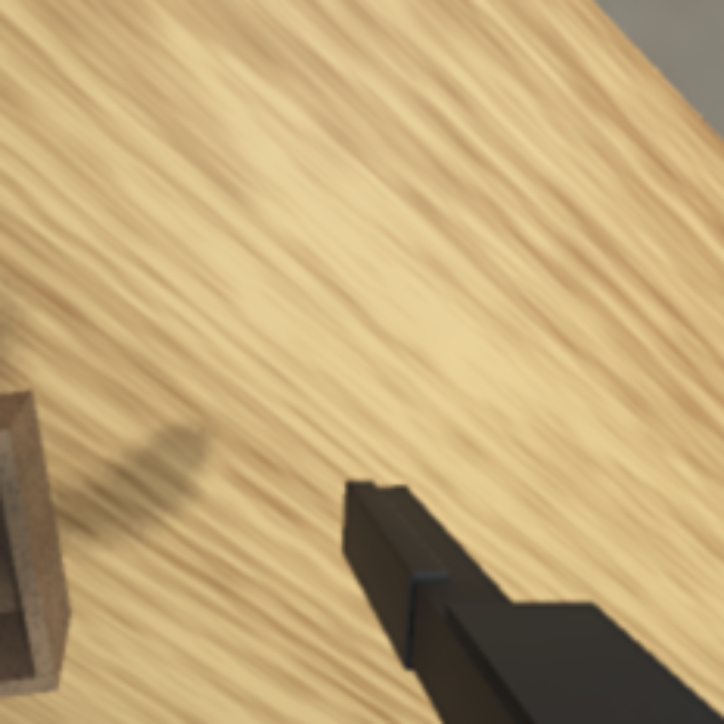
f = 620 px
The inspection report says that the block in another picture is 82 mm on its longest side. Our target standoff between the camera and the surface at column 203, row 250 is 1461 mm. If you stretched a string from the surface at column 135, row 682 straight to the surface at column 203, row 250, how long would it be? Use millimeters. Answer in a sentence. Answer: As the crow flies, the surface at column 135, row 682 to the surface at column 203, row 250 is 213 mm.
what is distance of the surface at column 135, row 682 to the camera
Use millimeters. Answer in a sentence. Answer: The surface at column 135, row 682 sits 289 mm from the camera.
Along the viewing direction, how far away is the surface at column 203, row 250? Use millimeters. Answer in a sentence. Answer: Measured from the camera, the surface at column 203, row 250 is 249 mm away.
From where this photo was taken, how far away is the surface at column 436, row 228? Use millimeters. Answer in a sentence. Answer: The scene depth at the surface at column 436, row 228 is 281 mm.
